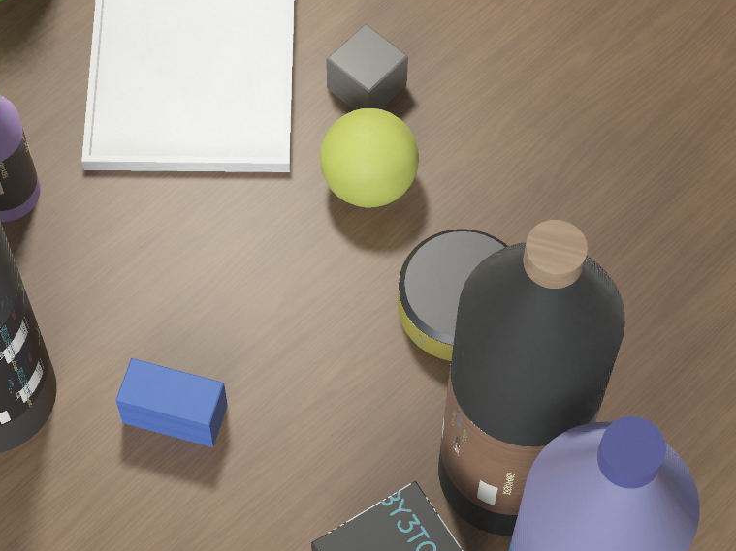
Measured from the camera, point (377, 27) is 1.326 meters away.
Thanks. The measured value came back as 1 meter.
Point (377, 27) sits 1 meter from the camera.
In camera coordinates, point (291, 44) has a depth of 0.984 meters.
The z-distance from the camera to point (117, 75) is 0.982 meters.
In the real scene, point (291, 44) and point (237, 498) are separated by 0.254 meters, point to point.
